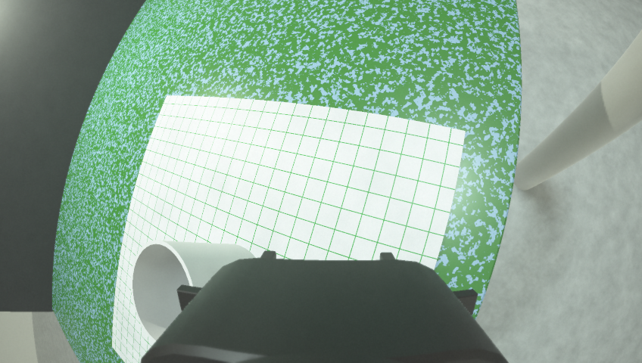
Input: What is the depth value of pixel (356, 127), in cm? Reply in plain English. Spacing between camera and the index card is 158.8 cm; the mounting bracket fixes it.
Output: Pixel (356, 127) sits 23.3 cm from the camera.
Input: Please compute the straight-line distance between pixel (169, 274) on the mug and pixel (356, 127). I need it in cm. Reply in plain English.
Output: The distance from pixel (169, 274) on the mug to pixel (356, 127) is 21.9 cm.
